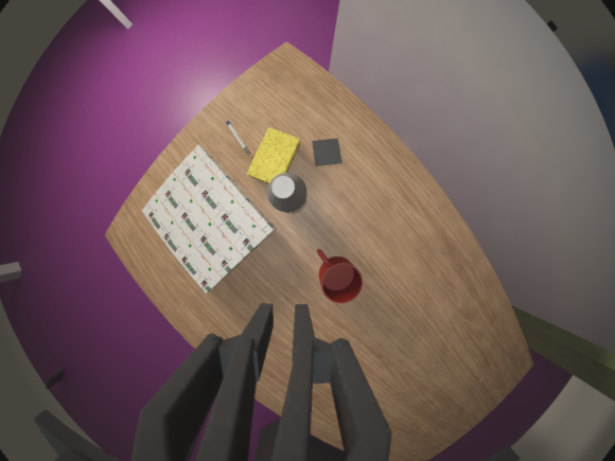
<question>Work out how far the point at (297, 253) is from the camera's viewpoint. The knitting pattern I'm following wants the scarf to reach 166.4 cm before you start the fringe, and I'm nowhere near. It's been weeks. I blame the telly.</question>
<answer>51.6 cm</answer>
